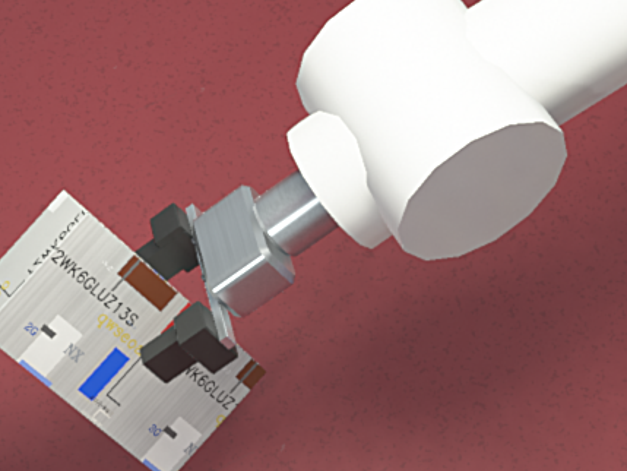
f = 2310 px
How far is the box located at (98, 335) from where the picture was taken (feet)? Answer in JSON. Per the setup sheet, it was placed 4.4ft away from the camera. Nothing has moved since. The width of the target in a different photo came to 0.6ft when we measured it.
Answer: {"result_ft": 4.4}
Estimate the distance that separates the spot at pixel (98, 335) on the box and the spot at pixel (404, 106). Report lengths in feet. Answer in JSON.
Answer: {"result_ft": 0.8}
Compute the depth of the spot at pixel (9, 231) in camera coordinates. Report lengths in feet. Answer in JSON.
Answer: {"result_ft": 5.2}
